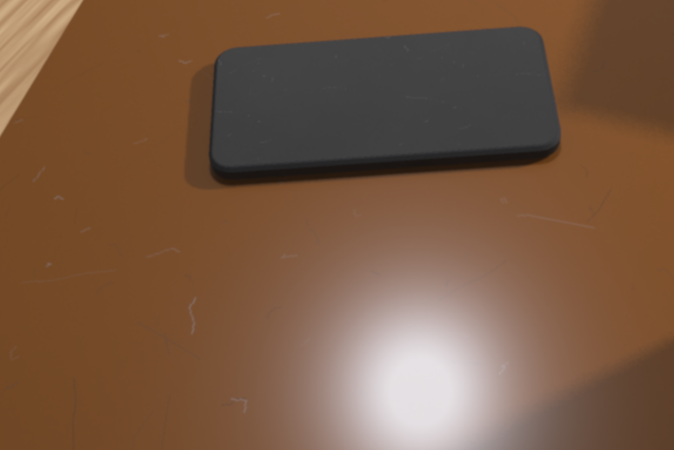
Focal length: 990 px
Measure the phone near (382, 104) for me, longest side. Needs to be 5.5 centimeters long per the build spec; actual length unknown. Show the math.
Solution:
Distance from the camera: about 43.0 cm
Endpoints: (211, 114), (552, 90)
Size in pixels = sqrt((552 - 211)^2 + (114 - 90)^2) = 342 px
Physical size = distance from the camera * size in pixels / focal length = 43.0 * 342 / 990 = 14.9 cm
